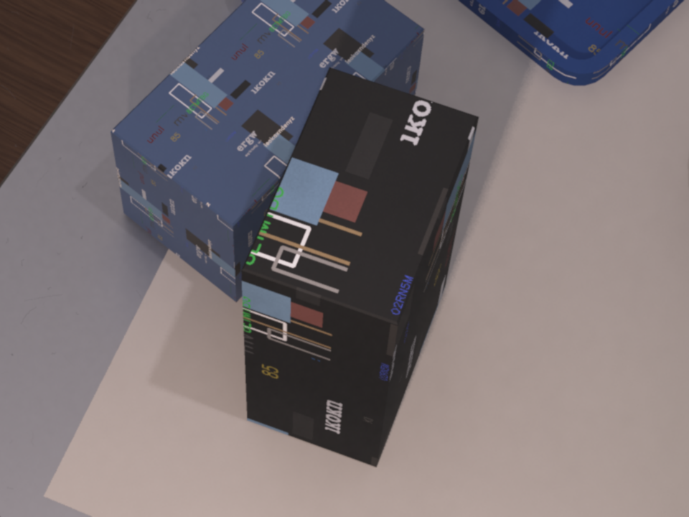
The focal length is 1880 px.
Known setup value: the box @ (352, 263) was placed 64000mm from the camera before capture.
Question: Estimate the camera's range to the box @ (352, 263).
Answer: Roughly 684mm. The 64000mm figure must have the wrong number or unit.

